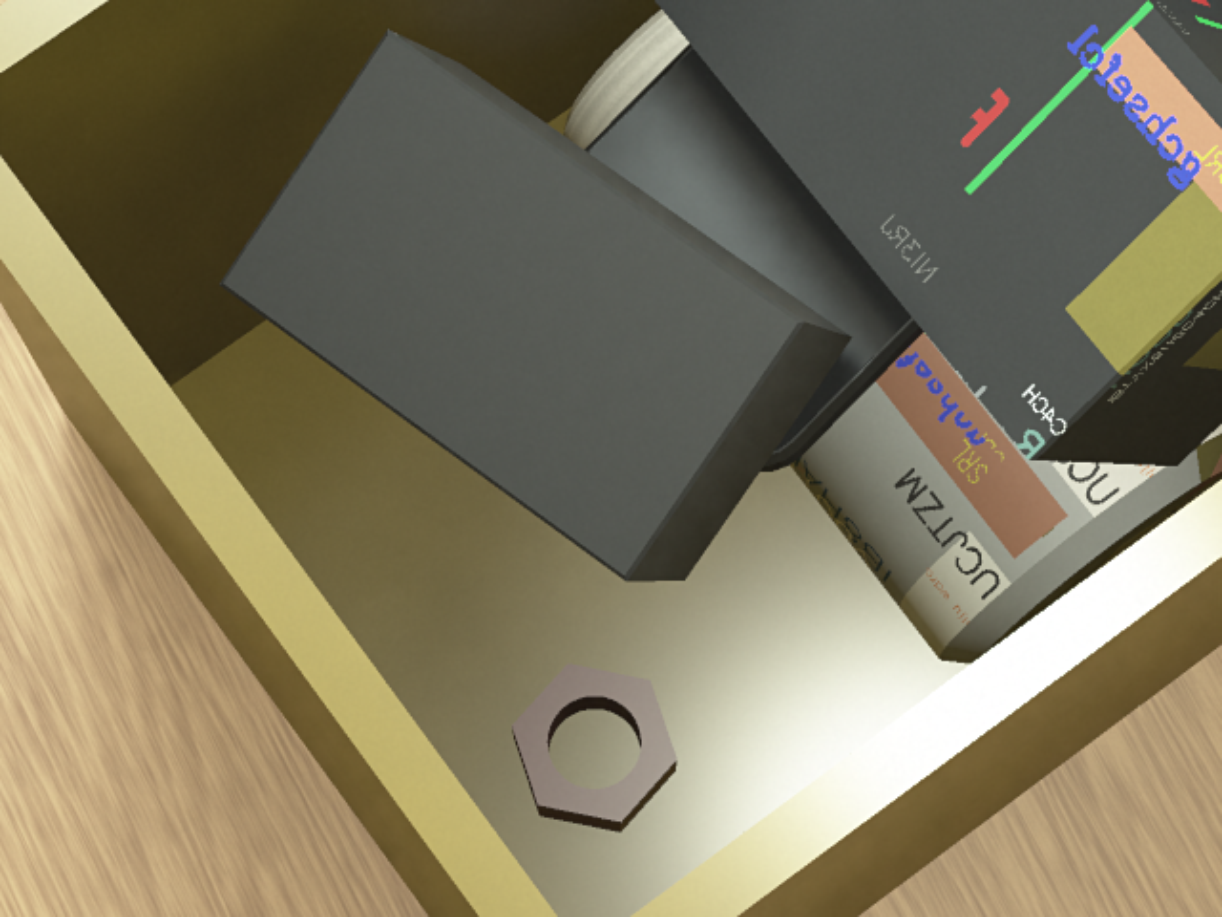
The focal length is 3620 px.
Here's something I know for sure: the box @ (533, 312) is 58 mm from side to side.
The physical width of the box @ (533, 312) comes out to 58 mm.
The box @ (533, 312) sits 648 mm from the camera.
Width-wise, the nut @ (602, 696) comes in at 32 mm.
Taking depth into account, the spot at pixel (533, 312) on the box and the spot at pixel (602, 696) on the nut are 169 mm apart.
